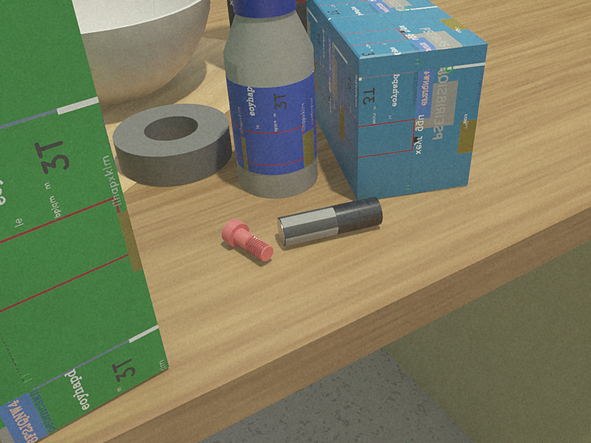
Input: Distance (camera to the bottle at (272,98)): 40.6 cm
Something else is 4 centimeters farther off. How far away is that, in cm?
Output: That would be 44.6 centimeters.
